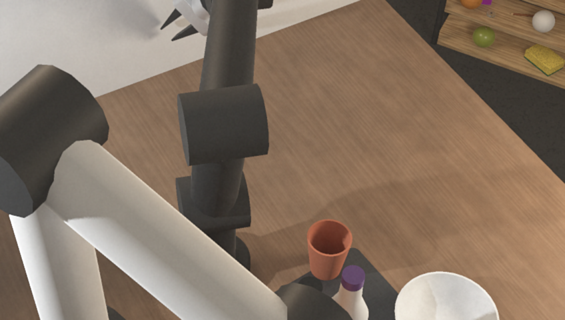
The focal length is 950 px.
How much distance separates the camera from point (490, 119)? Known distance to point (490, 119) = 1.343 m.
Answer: 1.343 m
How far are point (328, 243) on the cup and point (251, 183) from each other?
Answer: 0.148 m
